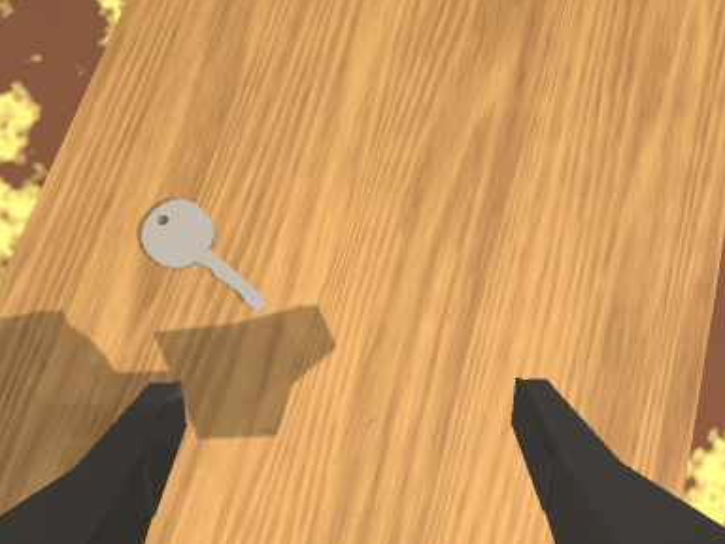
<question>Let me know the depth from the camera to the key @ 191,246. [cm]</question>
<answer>24.9</answer>
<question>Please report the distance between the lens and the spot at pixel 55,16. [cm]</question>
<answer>26.7</answer>
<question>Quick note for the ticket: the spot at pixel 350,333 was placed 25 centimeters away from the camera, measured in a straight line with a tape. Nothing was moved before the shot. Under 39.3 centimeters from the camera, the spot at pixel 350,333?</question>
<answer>Yes</answer>
